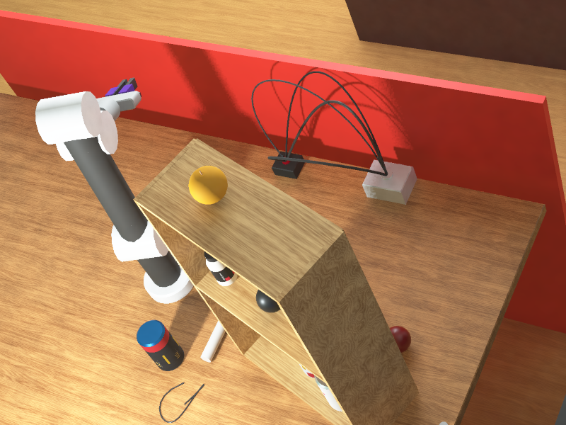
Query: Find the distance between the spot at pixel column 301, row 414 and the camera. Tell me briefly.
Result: Around 7.7 feet.
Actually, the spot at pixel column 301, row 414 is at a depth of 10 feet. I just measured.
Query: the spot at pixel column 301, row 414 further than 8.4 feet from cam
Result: Yep
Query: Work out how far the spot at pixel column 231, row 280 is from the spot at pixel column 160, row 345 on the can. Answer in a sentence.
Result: It comes to 1.3 feet.
